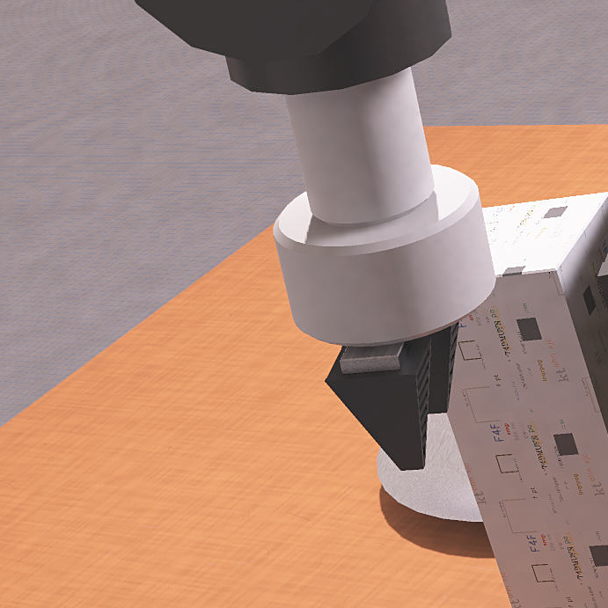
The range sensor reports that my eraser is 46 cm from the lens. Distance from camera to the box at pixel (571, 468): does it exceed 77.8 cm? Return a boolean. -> true
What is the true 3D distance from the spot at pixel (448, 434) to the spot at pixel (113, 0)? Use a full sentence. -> Going straight from the spot at pixel (448, 434) to the spot at pixel (113, 0) covers 398.1 cm.
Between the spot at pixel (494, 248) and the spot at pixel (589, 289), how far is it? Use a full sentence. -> The distance from the spot at pixel (589, 289) to the spot at pixel (494, 248) is 4.3 cm.
